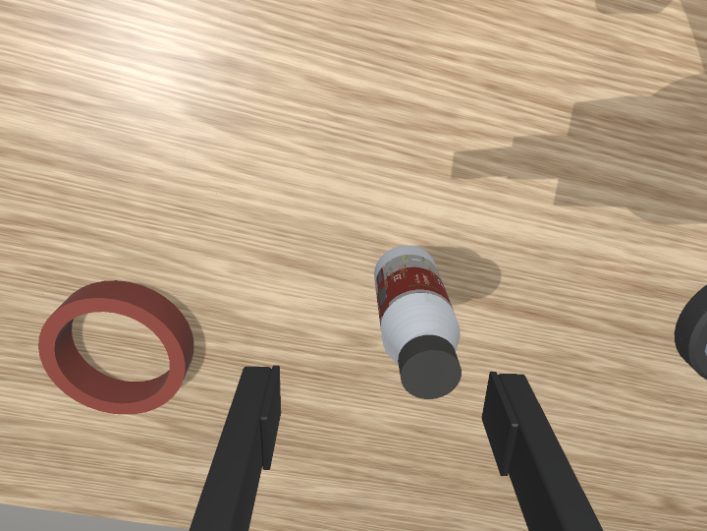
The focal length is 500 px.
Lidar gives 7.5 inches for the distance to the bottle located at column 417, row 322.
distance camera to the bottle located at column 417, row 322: 7.5 inches.
